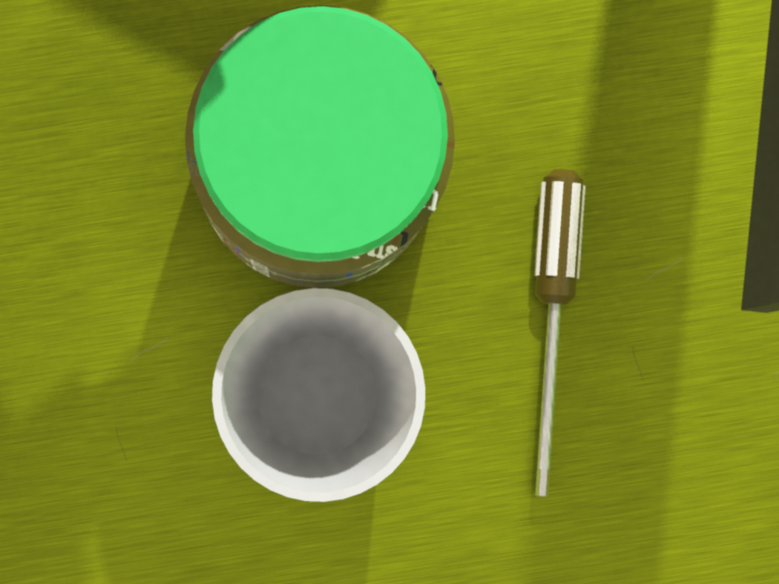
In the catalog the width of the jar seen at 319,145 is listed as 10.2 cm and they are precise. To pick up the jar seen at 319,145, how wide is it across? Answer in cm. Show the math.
True size = 10.2 cm (your figure)
So the width is 10.2 cm.
